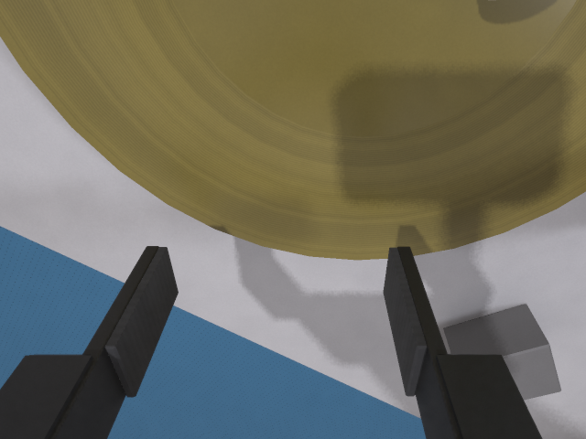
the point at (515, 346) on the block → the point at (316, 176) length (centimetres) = 13.1
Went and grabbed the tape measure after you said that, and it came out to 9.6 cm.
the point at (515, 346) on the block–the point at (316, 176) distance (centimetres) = 9.6
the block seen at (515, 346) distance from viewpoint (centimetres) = 13.4
